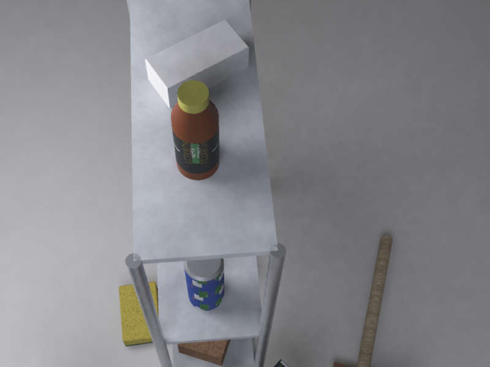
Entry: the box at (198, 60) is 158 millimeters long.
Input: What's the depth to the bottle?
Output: 944 millimeters.
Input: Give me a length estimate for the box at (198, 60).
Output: 158 millimeters.
